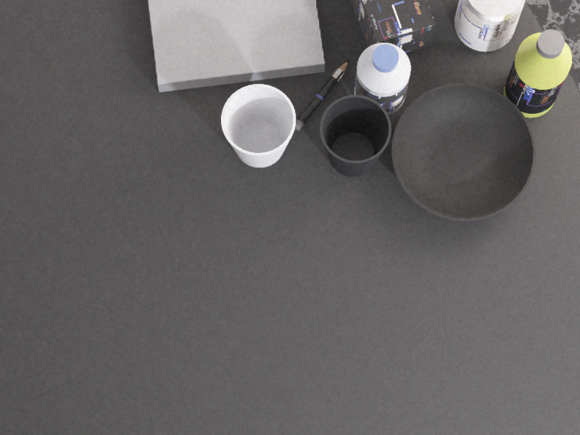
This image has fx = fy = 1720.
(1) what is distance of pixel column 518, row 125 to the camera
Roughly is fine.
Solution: Around 7 ft.
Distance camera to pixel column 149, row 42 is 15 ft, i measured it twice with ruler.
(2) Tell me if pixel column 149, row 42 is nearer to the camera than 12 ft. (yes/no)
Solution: no
